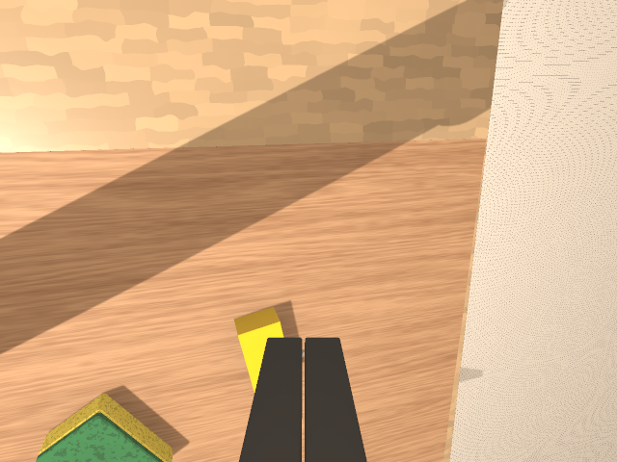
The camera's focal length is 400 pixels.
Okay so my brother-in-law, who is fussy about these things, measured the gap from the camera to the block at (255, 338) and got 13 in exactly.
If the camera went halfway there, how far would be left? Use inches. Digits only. 6.5
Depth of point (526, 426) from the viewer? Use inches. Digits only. 78.9
